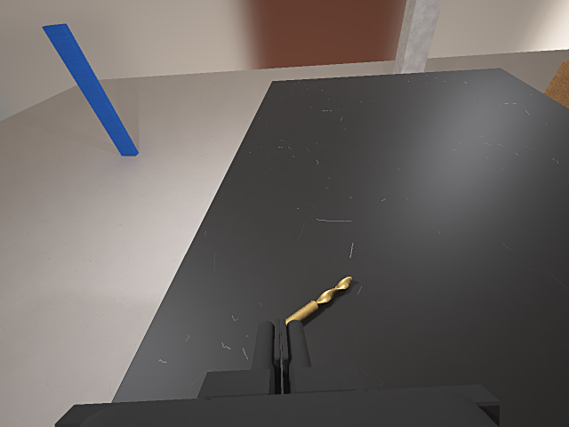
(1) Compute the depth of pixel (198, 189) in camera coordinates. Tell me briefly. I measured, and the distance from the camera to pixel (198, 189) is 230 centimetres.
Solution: 230 centimetres, going by the figure you gave.
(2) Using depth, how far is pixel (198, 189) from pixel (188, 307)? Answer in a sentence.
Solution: I get 215.7 centimetres.
